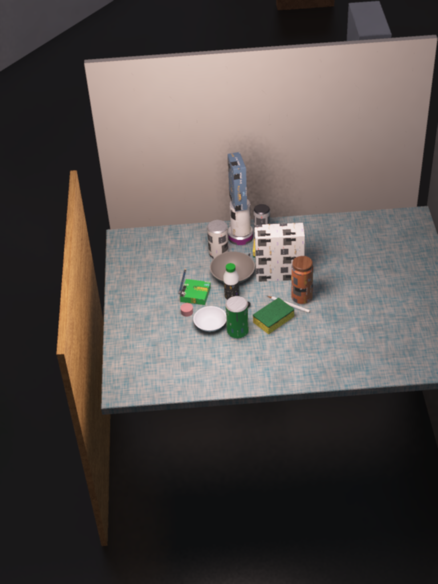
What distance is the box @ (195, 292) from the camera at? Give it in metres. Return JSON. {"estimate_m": 3.12}
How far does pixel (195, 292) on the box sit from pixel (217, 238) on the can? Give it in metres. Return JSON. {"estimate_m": 0.2}
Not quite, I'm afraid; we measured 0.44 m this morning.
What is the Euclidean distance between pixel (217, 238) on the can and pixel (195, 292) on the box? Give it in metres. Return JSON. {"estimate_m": 0.44}
